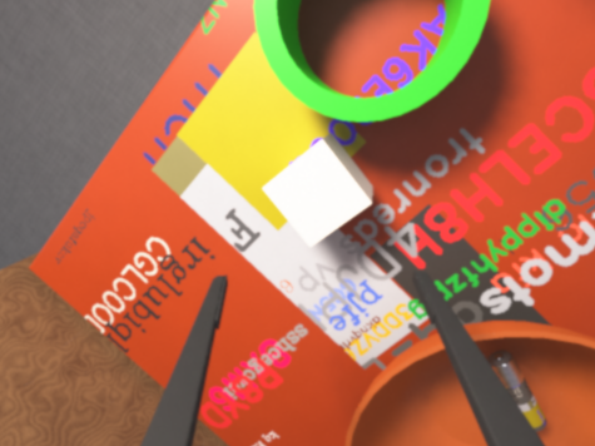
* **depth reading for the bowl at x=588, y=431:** 24.1 cm.
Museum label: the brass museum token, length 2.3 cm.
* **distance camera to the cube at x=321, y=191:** 20.1 cm.
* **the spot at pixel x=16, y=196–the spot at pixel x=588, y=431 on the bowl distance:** 137 cm.
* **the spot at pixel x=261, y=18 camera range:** 17.5 cm.
